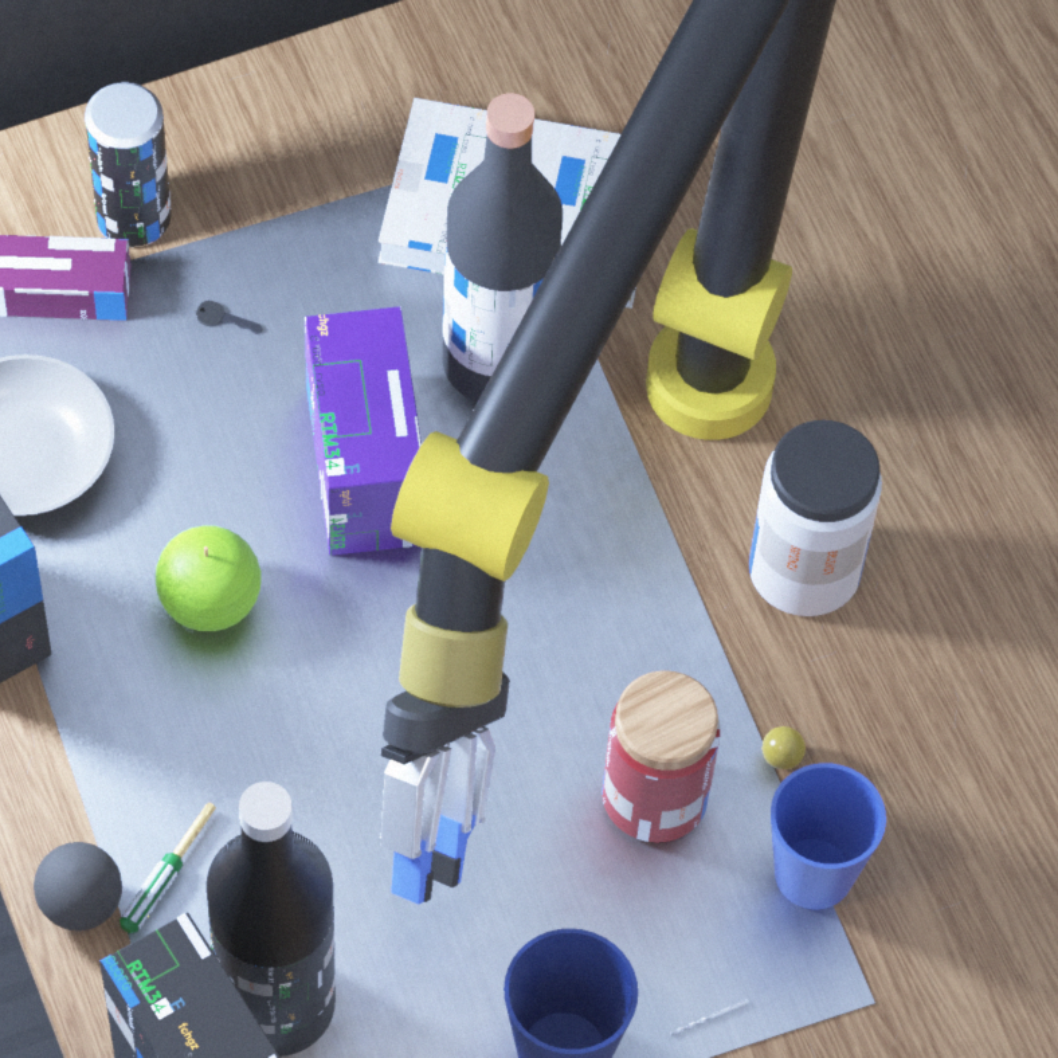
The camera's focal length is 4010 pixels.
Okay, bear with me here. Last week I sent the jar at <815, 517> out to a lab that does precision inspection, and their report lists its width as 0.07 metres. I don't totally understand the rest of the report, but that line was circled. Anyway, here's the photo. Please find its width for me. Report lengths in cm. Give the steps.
Actual size = 7.0 cm, as given
Answer: 7.0 cm
